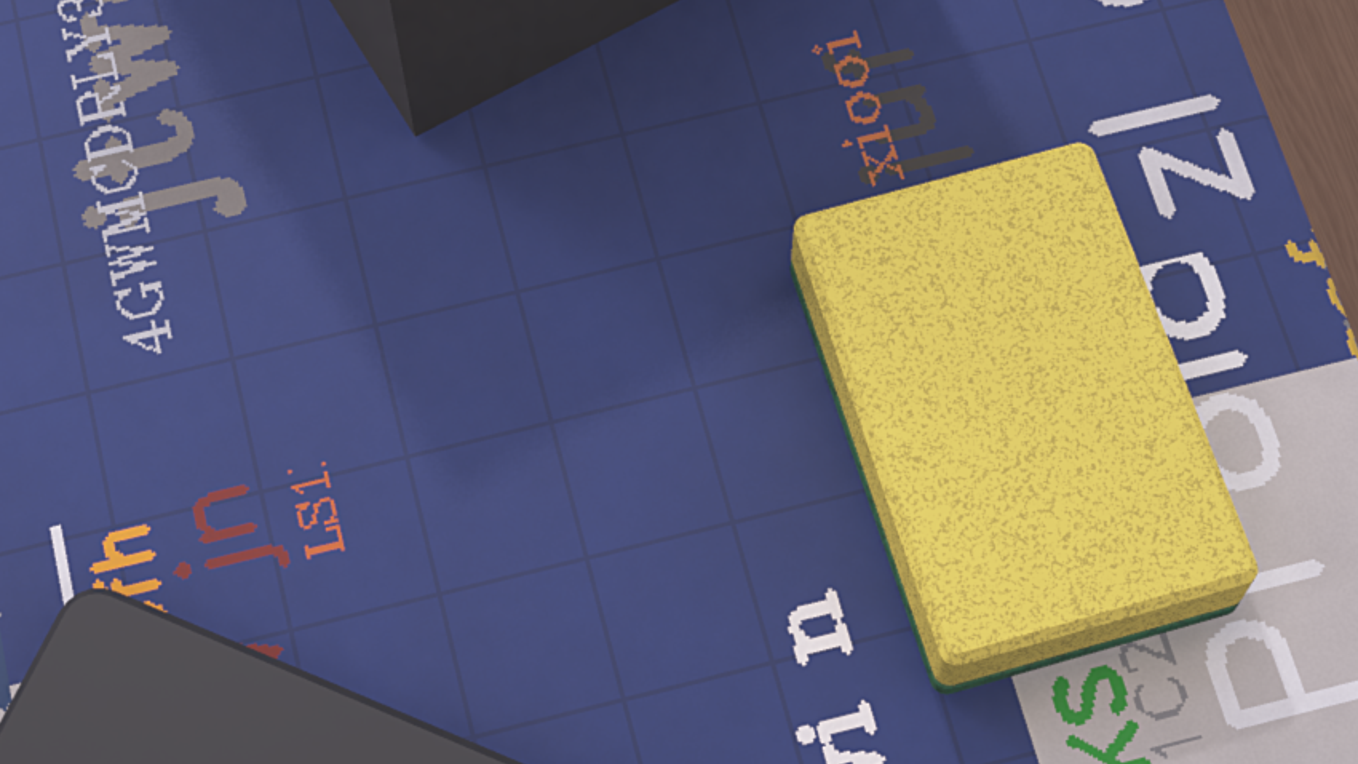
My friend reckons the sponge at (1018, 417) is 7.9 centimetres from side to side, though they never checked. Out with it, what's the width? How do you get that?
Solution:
Depth: about 58.0 cm
Edges: (858, 469), (1174, 360)
Size in the image = sqrt((1174 - 858)^2 + (469 - 360)^2) = 334 px
Focal length: about 2680 px
Physical size = depth * size in the image / focal length = 58.0 * 334 / 2680 = 7.2 cm
